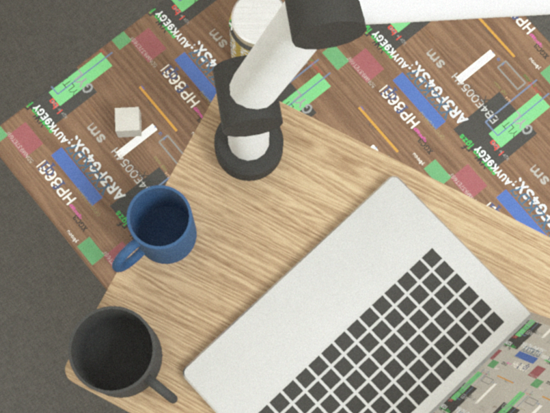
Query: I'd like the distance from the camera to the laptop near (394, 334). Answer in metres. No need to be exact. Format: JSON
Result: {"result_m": 1.3}
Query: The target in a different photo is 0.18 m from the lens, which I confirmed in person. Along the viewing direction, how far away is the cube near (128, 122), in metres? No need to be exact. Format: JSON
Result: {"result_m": 1.3}
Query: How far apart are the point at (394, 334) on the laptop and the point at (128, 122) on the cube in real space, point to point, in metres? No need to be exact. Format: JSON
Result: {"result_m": 0.4}
